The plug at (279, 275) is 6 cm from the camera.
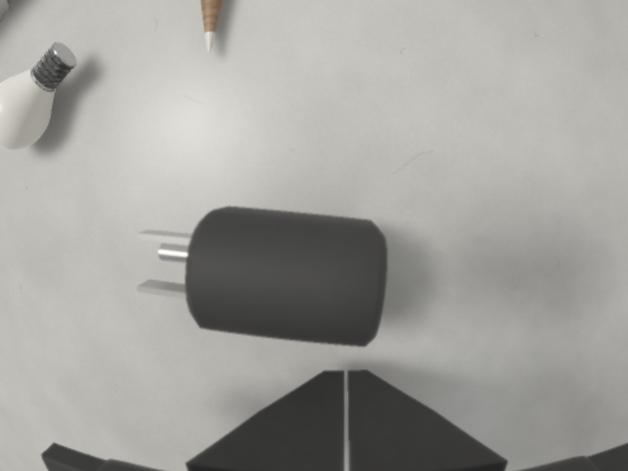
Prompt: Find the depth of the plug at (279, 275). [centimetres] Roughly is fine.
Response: 6

